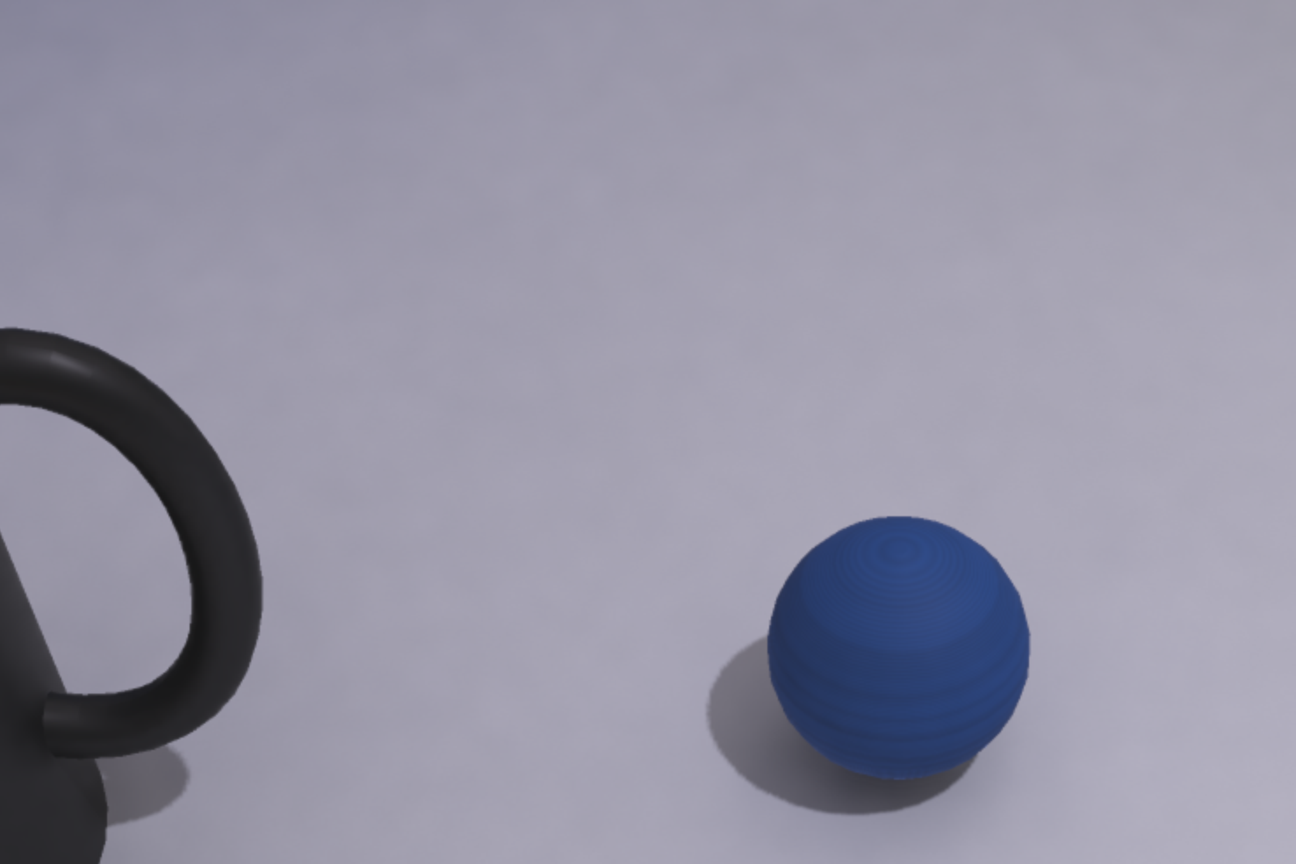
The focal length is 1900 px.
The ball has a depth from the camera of 0.289 meters.
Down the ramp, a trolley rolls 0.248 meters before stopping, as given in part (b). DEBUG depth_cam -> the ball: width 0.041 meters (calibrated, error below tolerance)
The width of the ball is 0.041 meters.
